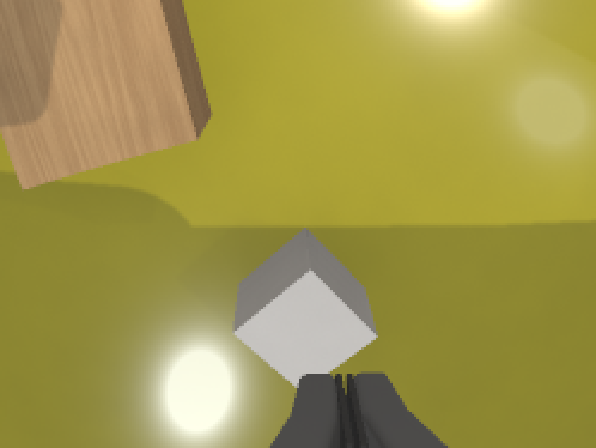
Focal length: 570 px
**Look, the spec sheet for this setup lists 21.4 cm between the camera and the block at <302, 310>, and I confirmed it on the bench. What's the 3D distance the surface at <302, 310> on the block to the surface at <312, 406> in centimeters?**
9 cm

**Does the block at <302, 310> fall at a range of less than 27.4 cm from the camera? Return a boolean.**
true

